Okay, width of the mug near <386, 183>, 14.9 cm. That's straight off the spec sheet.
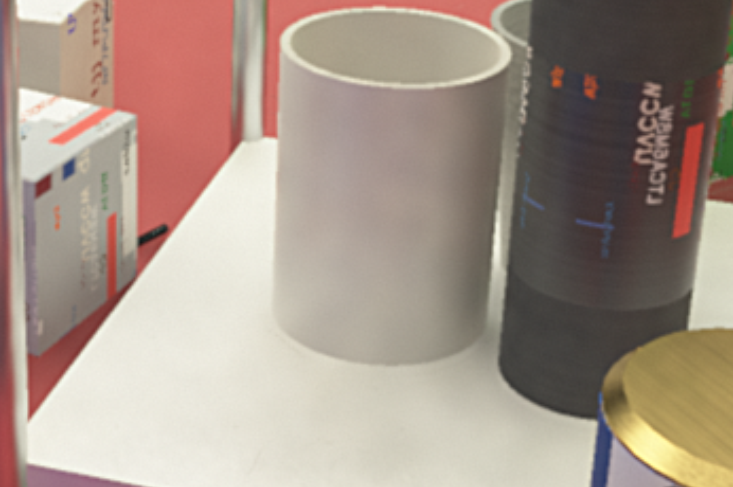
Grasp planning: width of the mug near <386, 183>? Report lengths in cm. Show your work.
Real size = 14.9 cm (given)
No estimate is needed, so the answer is 14.9 cm.
